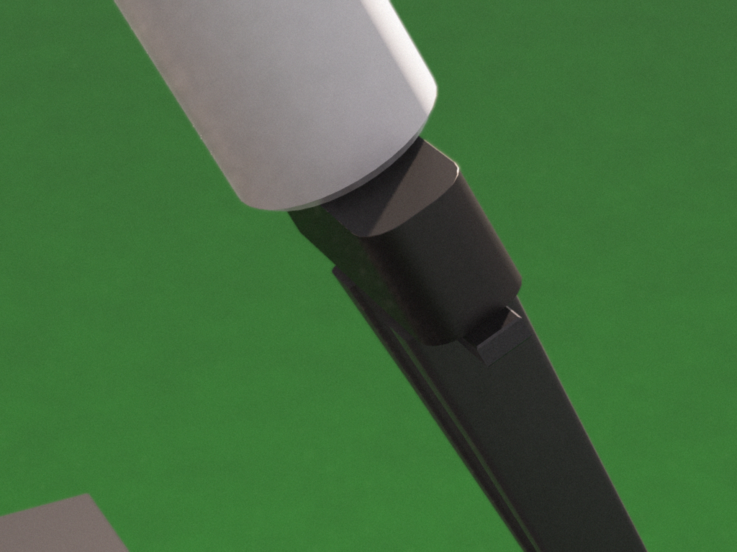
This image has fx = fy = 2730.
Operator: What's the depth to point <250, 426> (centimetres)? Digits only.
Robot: 265.8
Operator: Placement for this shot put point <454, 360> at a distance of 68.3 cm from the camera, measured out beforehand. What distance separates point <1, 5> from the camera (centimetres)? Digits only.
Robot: 379.3
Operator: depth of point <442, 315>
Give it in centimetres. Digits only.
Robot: 64.8
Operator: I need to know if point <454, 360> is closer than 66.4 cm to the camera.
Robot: no
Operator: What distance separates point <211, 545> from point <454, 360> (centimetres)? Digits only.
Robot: 207.8
